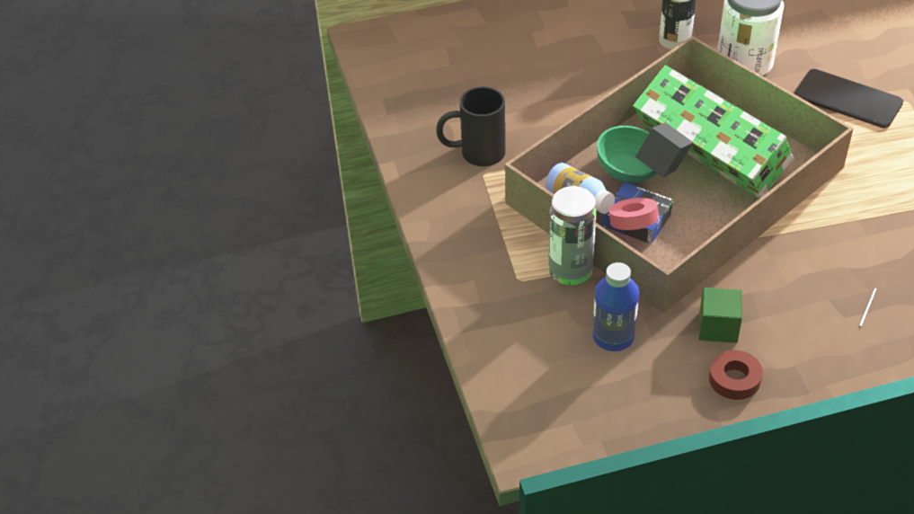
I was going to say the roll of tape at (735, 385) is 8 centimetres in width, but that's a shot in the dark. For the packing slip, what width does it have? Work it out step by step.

Distance ≈ 173.9 cm
Endpoints: (709, 375), (762, 375)
Apparent size = 762 − 709 = 53 px
Focal length ≈ 1370 px
Physical size = distance × apparent size / focal length = 173.9 × 53 / 1370 = 6.7 cm
